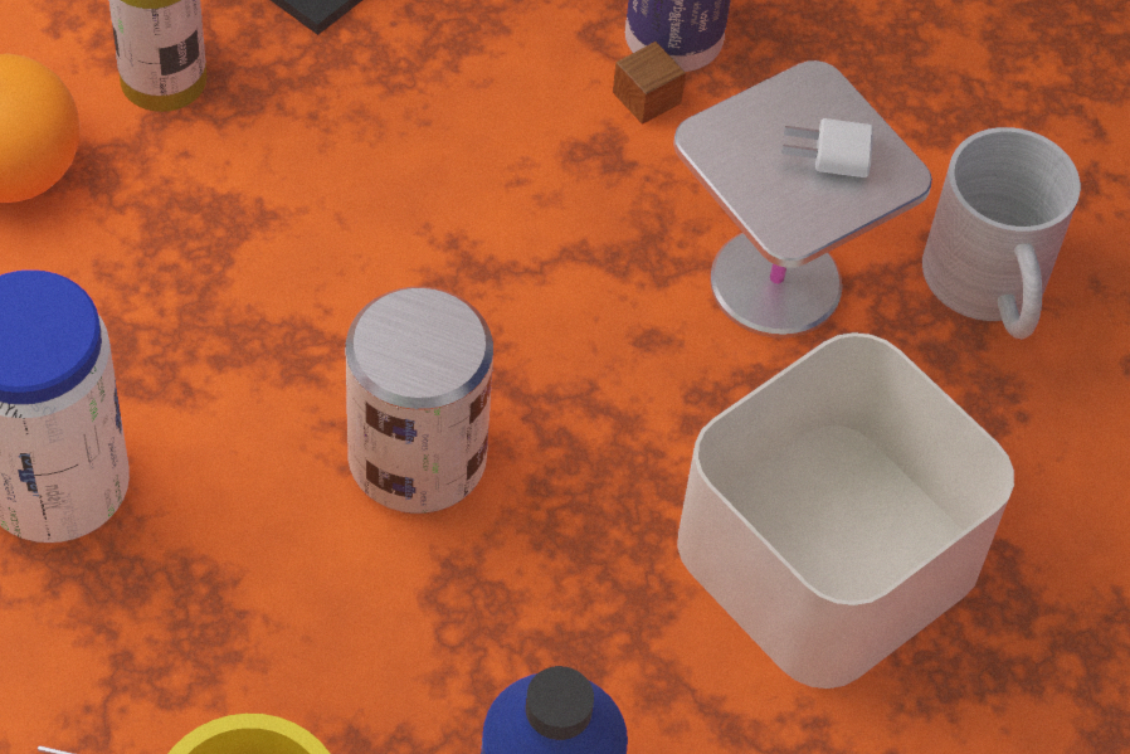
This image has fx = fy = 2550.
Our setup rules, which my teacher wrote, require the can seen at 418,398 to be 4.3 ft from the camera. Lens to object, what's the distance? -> Roughly 4.1 ft from the viewpoint.
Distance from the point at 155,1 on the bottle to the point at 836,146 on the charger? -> They're about 1.3 ft apart.
